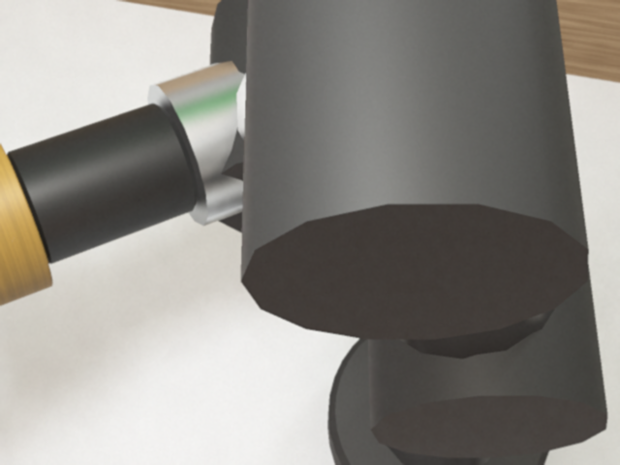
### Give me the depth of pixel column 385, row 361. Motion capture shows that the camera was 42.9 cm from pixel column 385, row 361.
42.9 cm

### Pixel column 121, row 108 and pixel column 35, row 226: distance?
27.1 cm

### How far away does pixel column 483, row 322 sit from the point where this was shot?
32.8 cm

